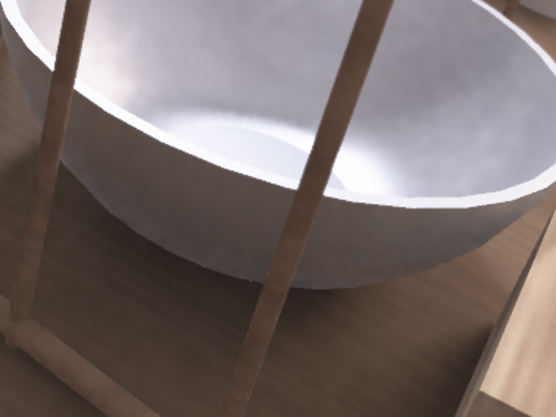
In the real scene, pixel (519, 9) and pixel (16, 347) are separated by 11.3 inches, point to point.
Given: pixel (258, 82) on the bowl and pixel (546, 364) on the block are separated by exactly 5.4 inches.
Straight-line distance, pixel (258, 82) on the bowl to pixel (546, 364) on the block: 5.4 inches.
